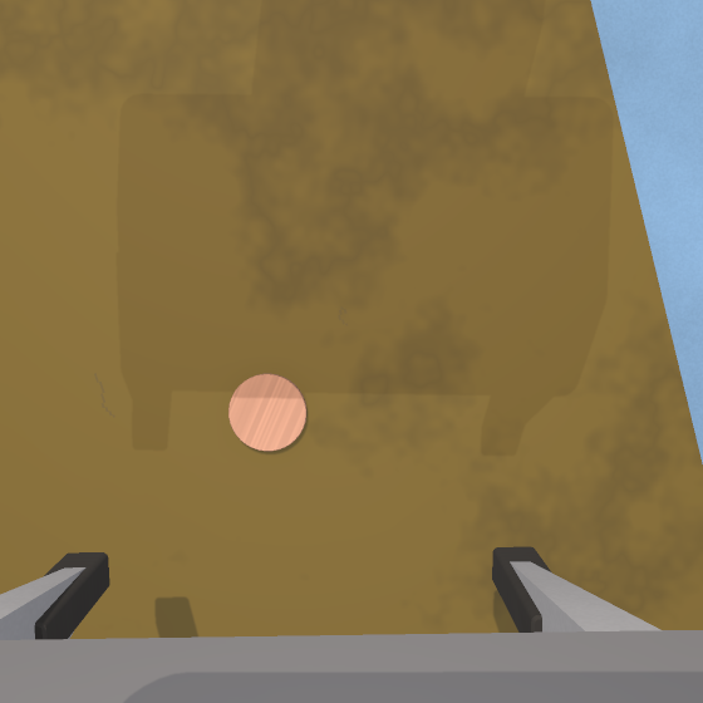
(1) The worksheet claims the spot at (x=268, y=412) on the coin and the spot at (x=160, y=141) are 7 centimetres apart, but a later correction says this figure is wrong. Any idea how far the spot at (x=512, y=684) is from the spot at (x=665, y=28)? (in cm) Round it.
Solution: 16 centimetres.
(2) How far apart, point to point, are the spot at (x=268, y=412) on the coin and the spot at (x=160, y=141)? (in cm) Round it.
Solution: 8 centimetres.
